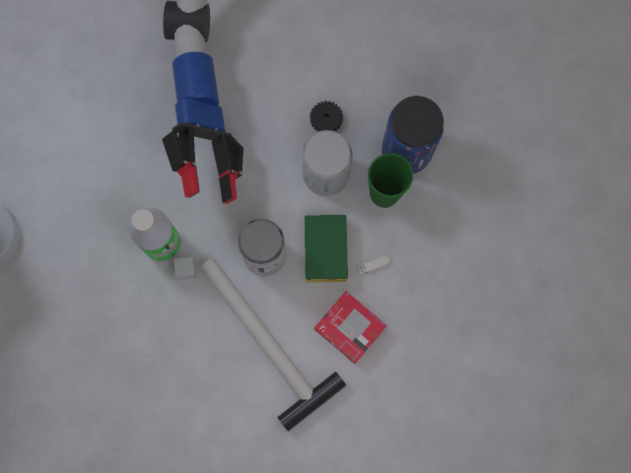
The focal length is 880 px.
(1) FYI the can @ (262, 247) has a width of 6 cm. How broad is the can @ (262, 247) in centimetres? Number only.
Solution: 6
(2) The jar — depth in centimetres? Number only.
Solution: 121
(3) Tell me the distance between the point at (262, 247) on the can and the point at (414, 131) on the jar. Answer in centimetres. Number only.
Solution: 26
